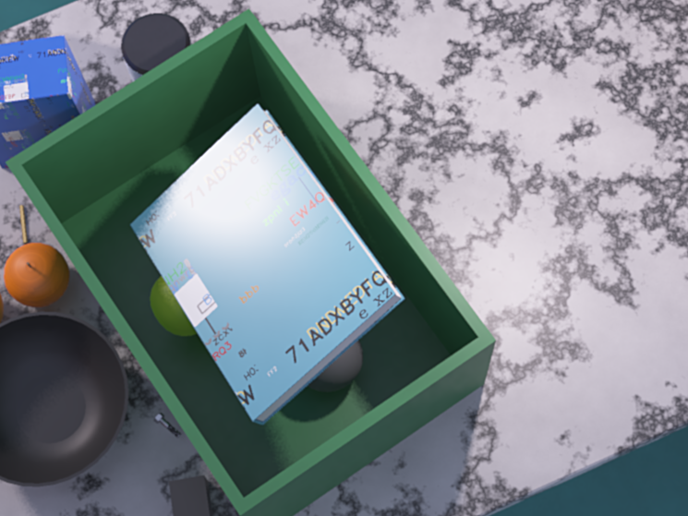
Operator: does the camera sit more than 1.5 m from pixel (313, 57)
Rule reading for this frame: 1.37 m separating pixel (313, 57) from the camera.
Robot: No.
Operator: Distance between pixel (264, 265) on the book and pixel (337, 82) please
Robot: Roughly 0.26 m.
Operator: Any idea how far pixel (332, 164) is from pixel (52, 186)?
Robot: Roughly 0.23 m.
